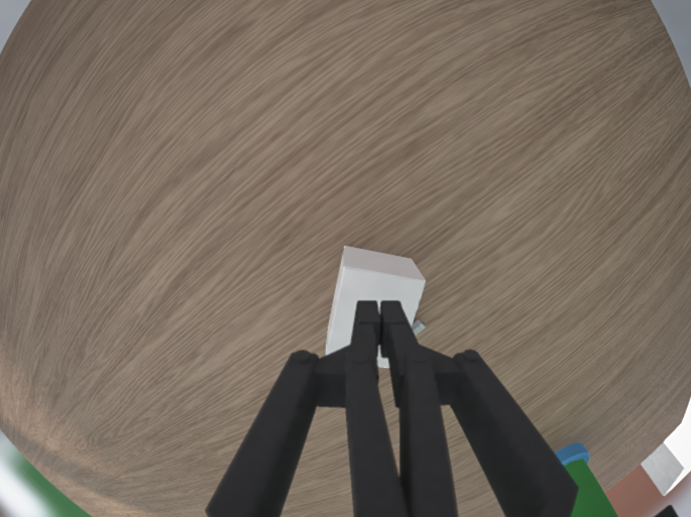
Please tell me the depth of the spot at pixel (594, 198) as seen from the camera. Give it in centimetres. 14.7 cm.
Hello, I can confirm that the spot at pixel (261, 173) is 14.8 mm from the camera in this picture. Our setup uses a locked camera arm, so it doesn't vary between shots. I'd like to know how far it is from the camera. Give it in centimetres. I think there's been a mix-up: it looks like 14.8 cm, not 14.8 mm.
